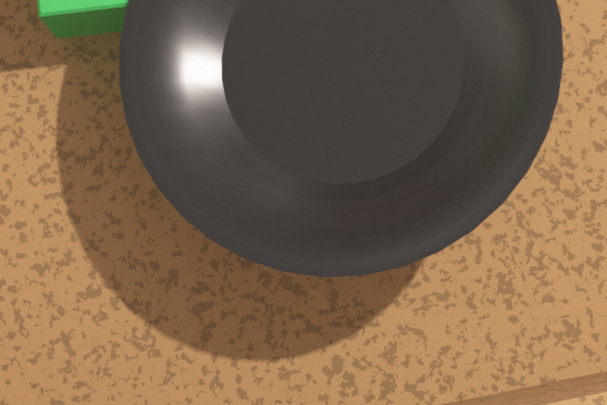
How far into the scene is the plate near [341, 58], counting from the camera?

22.3 inches

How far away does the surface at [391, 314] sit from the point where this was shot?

23.7 inches

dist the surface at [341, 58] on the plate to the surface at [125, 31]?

3.1 inches

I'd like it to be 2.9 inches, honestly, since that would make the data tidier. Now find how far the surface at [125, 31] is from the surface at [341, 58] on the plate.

3.1 inches

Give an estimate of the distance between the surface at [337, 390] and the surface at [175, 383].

2.4 inches

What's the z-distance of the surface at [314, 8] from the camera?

22.4 inches

